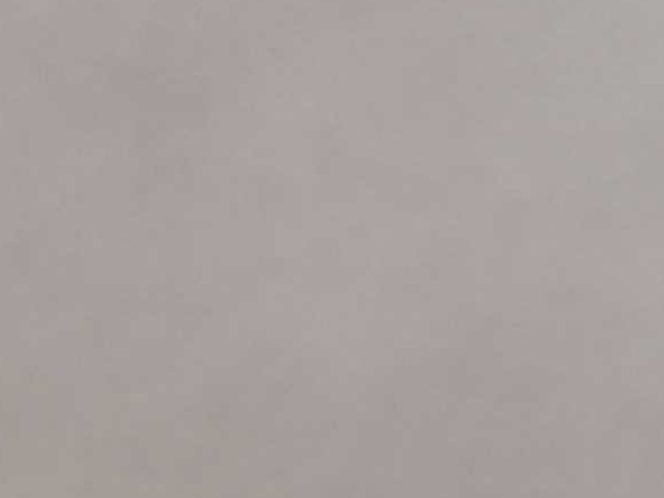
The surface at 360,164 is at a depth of 418 mm.
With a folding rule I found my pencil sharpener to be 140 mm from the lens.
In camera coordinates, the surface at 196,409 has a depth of 434 mm.
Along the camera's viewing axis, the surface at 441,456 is 443 mm out.
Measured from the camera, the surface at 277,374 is 433 mm away.
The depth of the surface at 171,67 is 408 mm.
